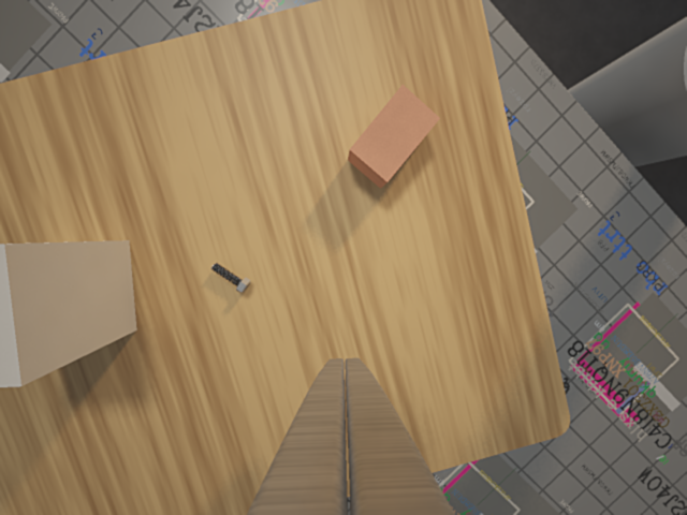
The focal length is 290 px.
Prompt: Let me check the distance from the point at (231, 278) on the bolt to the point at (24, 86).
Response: 170 millimetres

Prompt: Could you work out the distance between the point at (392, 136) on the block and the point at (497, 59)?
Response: 95 millimetres

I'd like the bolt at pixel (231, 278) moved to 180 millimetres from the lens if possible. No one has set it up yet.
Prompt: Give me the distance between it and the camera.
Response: 183 millimetres

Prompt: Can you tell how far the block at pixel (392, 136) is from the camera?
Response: 164 millimetres

